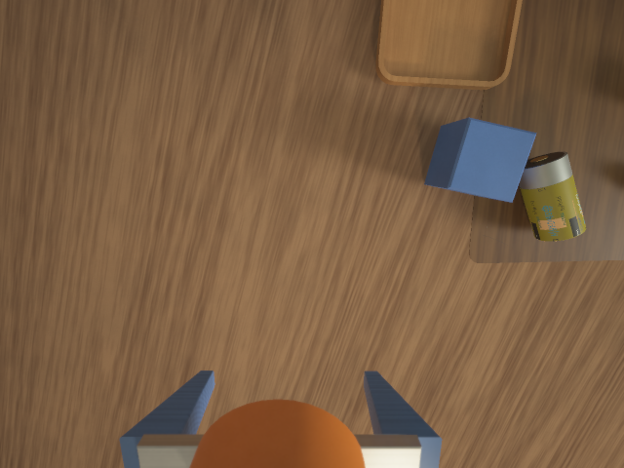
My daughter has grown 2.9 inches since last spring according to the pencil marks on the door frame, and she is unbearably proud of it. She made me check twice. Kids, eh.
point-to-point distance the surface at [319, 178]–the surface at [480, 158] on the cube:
4.6 inches
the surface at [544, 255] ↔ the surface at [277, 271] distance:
9.2 inches
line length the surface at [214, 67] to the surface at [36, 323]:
10.9 inches
